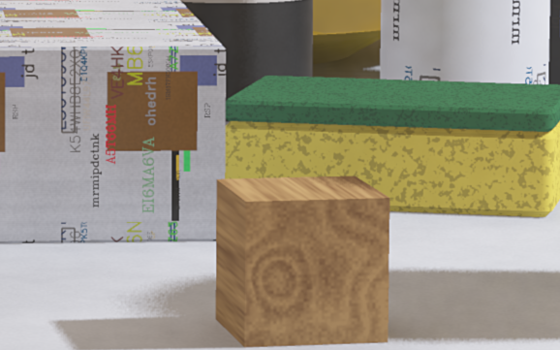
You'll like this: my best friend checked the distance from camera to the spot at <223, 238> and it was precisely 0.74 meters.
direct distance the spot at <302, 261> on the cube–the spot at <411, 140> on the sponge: 0.19 meters.
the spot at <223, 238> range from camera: 0.74 meters.
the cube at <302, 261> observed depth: 0.72 meters.
